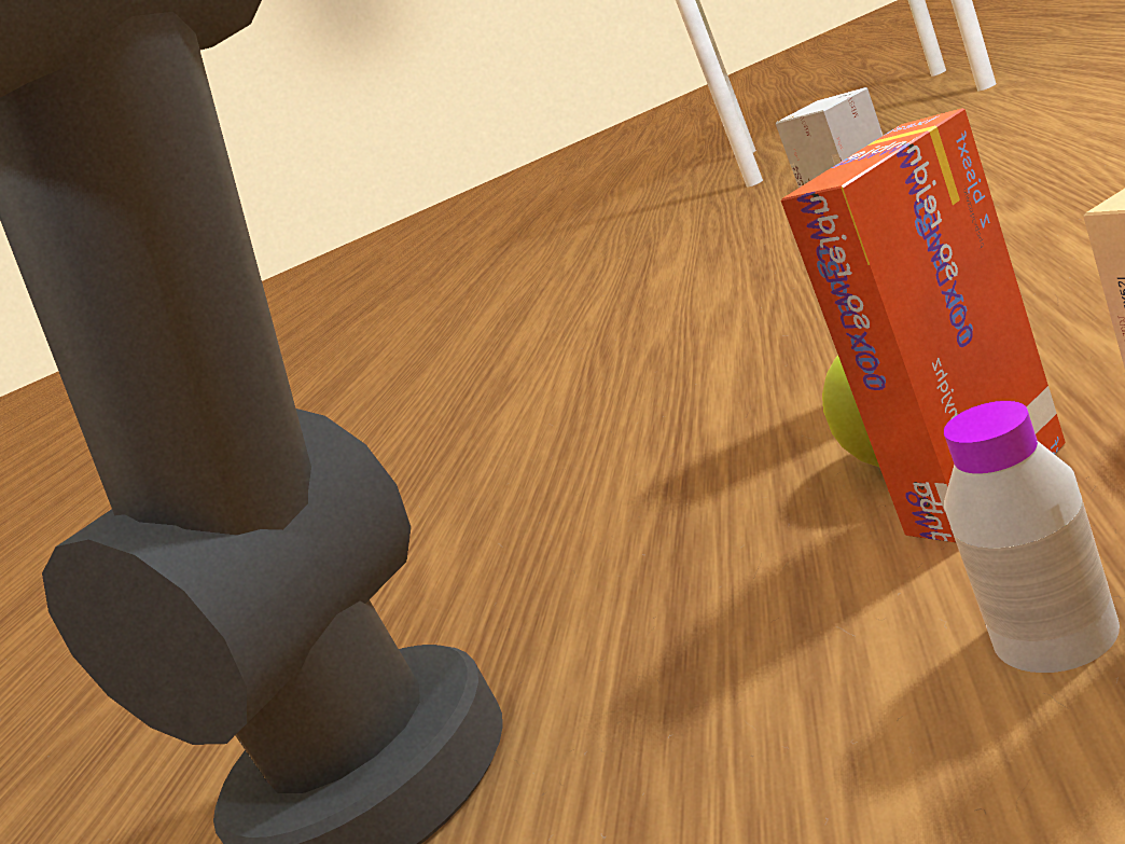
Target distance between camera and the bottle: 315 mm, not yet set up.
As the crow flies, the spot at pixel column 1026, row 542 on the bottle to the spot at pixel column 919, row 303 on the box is 134 mm.
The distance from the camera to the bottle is 361 mm.
